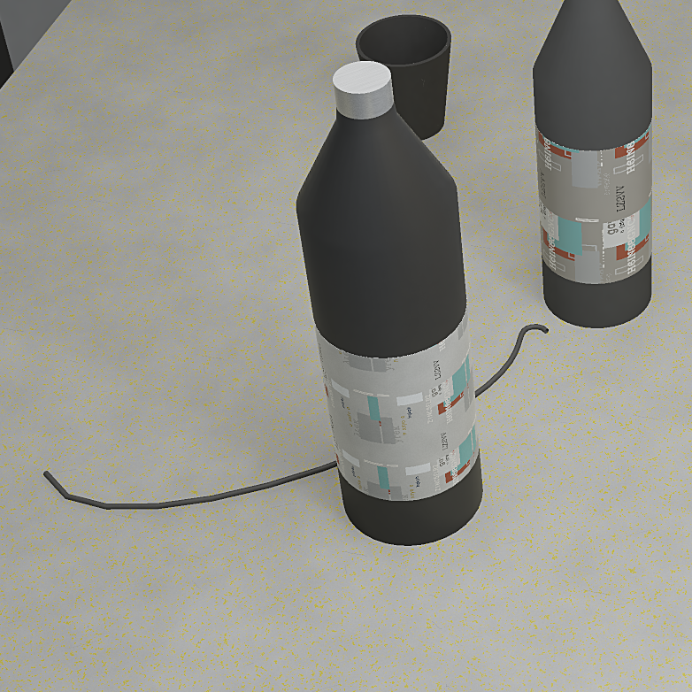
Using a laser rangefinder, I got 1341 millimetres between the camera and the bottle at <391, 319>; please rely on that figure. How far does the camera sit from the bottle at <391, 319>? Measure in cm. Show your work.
Depth = 134.1 cm (given)
Answer: 134.1 cm
